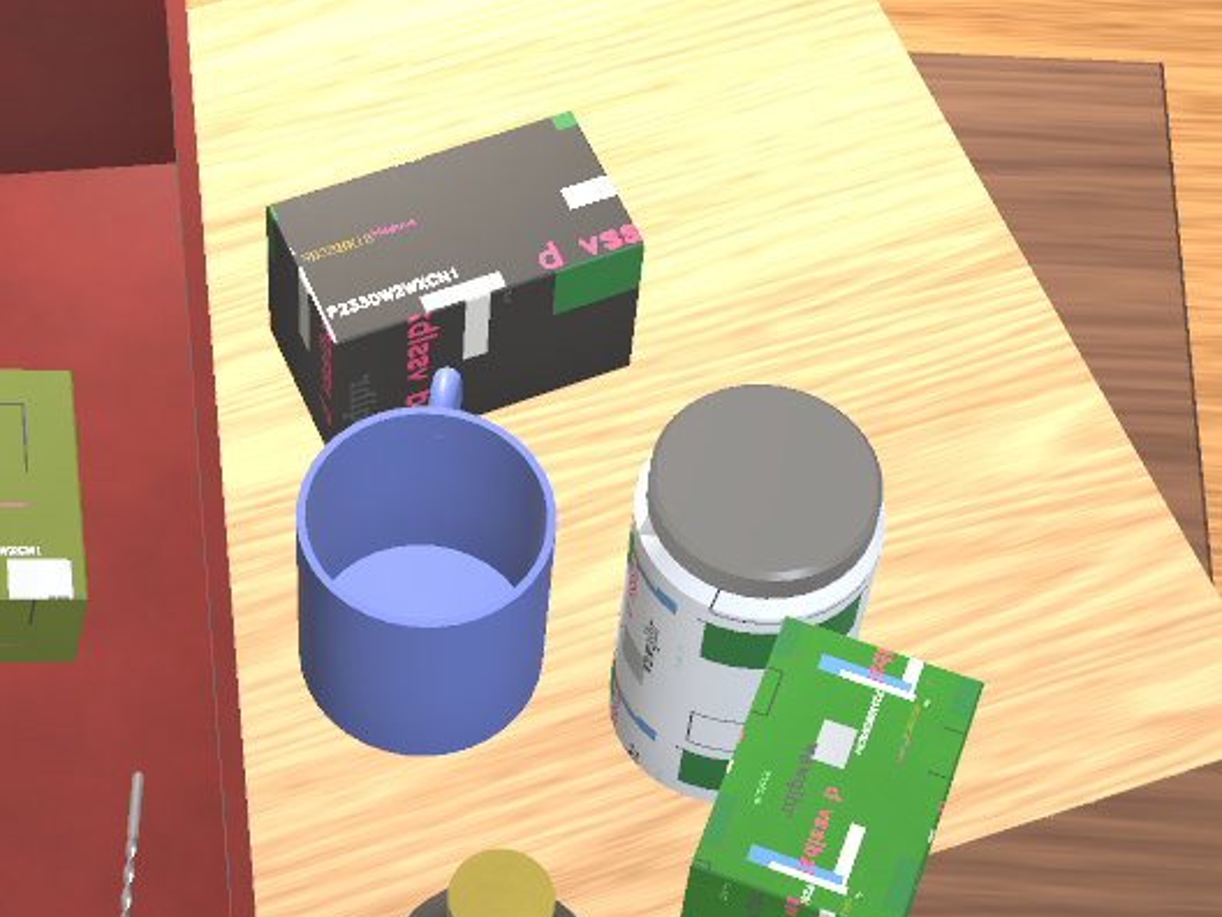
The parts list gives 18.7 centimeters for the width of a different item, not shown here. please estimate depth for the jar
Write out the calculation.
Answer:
Real size ≈ 7.7 cm
Opposite edges: (625, 563), (860, 622)
Size in the image = √((860 - 625)² + (622 - 563)²) = 242 px
Focal length ≈ 3360 px
Distance from the camera = focal length × real size / size in the image = 3360 × 7.7 / 242 = 106.9 cm
